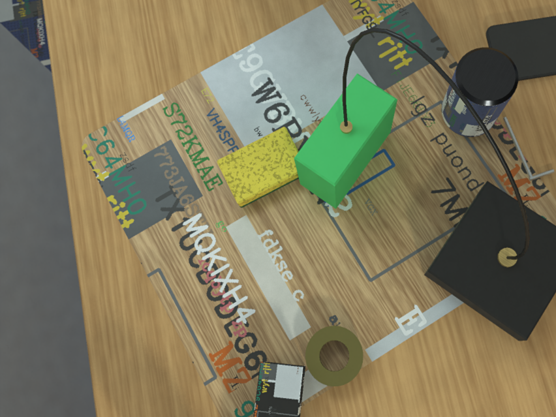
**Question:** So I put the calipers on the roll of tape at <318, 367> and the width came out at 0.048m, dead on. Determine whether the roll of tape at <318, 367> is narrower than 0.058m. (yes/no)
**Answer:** yes

